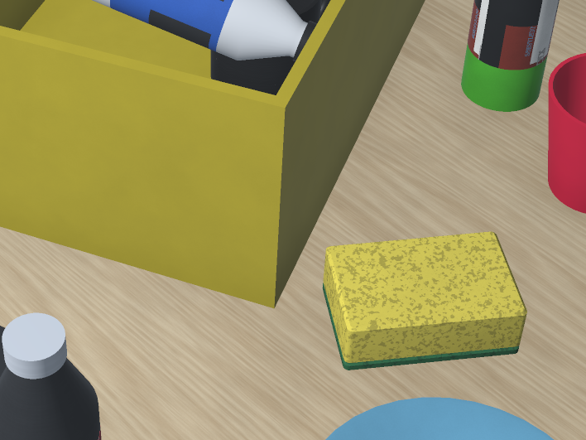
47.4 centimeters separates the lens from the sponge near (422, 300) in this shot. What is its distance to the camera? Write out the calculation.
Distance = 47.4 cm (given)
So the depth is 47.4 cm.
